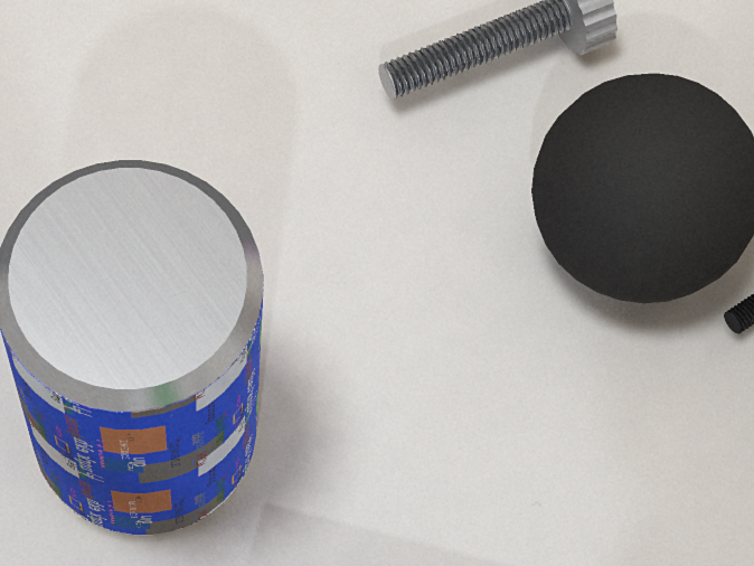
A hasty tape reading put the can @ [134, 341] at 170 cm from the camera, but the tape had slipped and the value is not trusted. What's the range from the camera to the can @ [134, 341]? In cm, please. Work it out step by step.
True size ≈ 6.2 cm
Endpoints: (6, 347), (260, 347)
Apparent size = 260 − 6 = 254 px
Focal length ≈ 2140 px
Depth = focal length × true size / apparent size = 2140 × 6.2 / 254 = 52.2 cm
